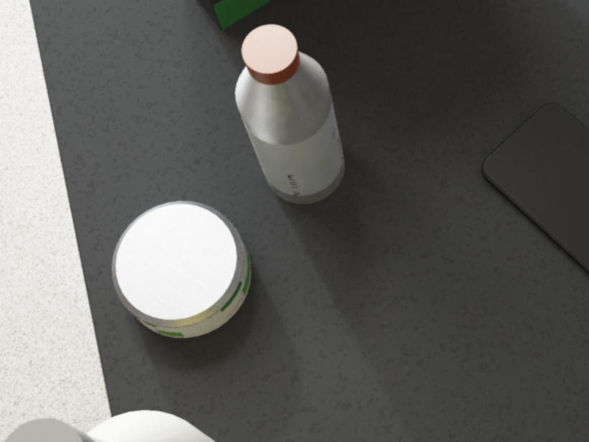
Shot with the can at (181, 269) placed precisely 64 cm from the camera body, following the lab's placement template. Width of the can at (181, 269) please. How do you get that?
Distance ≈ 64.0 cm (given)
Edges: (134, 220), (231, 317)
Size in pixels = √((231 - 134)² + (317 - 220)²) = 137 px
Focal length ≈ 990 px
Actual size = distance · size in pixels / focal length = 64.0 · 137 / 990 = 8.9 cm
